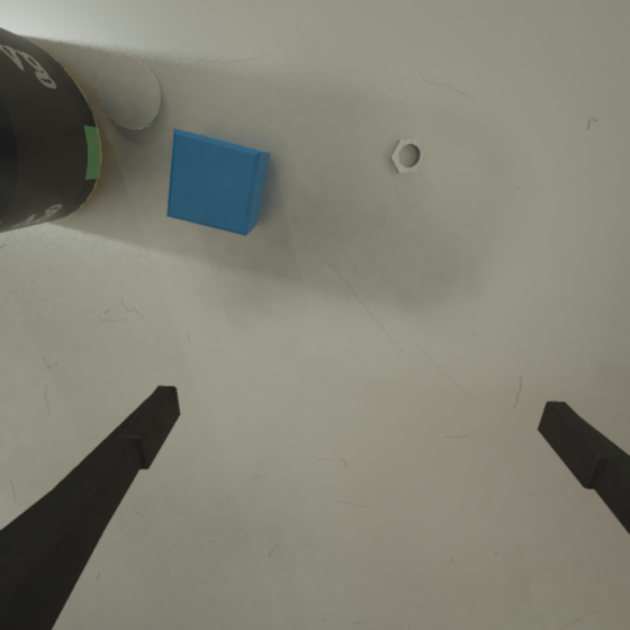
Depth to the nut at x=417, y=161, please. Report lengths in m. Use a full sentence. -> Relative to the camera, the nut at x=417, y=161 sits at a depth of 0.113m.
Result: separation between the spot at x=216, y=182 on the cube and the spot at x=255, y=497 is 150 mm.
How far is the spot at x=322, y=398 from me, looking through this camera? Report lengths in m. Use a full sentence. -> The z-distance from the camera to the spot at x=322, y=398 is 0.156m.
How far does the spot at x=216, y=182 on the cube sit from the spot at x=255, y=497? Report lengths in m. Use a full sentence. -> Going straight from the spot at x=216, y=182 on the cube to the spot at x=255, y=497 covers 0.15m.
